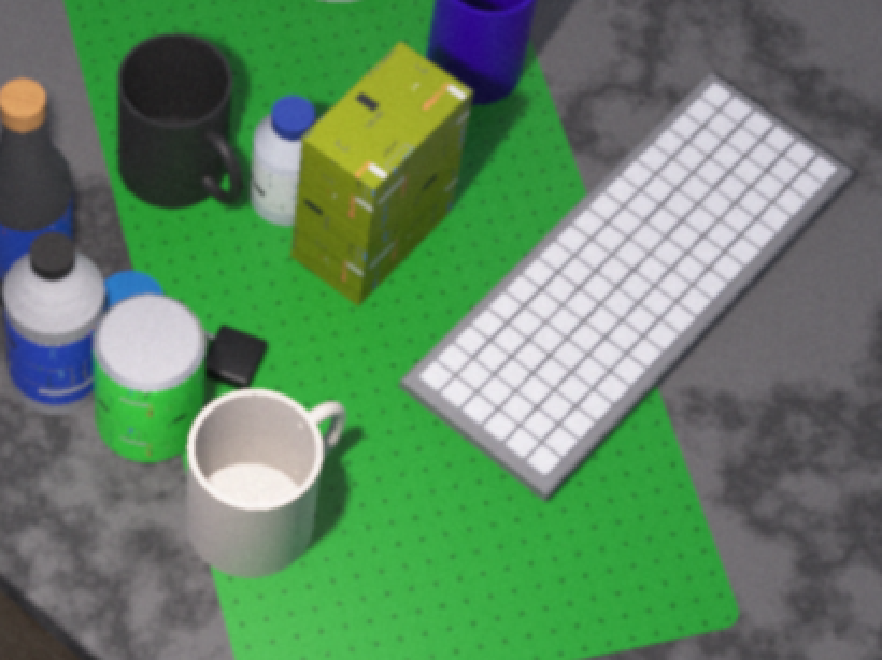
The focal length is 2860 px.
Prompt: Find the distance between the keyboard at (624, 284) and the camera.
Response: About 2.02 m.

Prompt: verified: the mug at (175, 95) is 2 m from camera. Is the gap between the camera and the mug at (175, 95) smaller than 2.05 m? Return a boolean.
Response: True

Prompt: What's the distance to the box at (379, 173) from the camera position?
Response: About 1.83 m.

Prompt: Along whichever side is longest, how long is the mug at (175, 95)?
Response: About 0.12 m.

